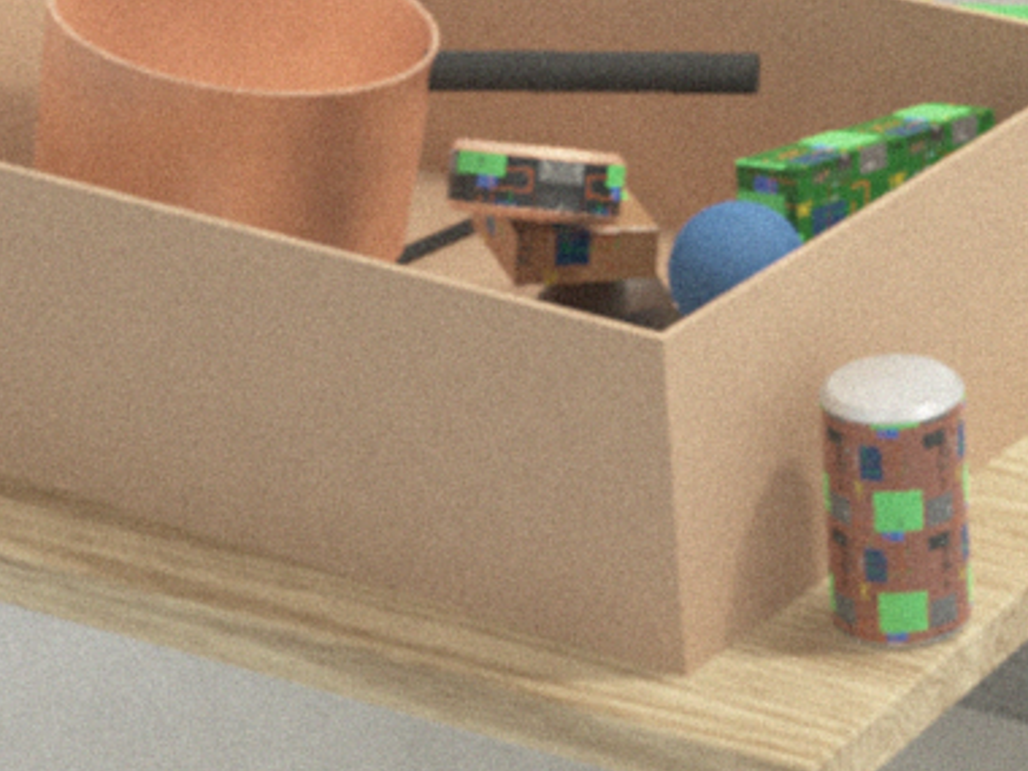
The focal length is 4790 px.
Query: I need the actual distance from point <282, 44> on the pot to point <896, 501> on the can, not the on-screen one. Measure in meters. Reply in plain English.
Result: Straight-line distance, point <282, 44> on the pot to point <896, 501> on the can: 0.58m.
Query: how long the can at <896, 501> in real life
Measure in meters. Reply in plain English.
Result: The span of the can at <896, 501> along its longest direction is 0.13m.
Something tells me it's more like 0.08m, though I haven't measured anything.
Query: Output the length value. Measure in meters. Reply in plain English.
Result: The longest visible dimension of the can at <896, 501> is 0.13m.
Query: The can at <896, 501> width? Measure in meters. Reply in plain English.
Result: Width-wise, the can at <896, 501> comes in at 0.06m.
